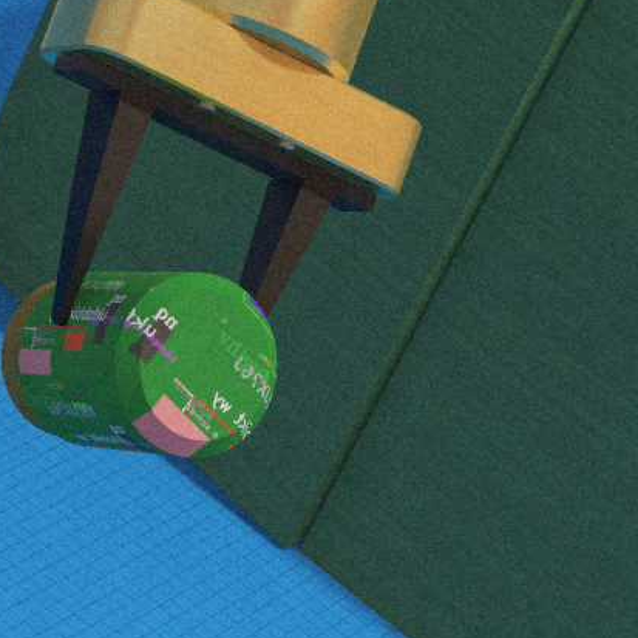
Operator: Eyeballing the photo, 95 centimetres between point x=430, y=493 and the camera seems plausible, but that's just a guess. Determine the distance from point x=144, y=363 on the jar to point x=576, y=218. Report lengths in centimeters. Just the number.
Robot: 37.2
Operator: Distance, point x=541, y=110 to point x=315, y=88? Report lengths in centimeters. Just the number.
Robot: 28.3
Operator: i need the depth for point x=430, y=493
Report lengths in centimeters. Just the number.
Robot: 157.9
